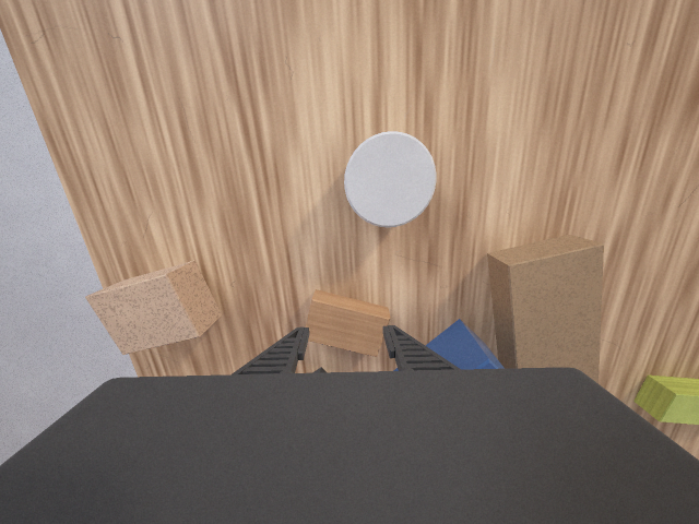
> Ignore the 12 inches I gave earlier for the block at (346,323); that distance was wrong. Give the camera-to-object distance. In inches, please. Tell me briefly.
Somewhere near 7 inches.
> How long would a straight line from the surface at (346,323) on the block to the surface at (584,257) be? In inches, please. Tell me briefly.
Estimated: 6 inches.
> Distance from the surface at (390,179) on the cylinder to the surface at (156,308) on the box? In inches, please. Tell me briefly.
Estimated: 7 inches.
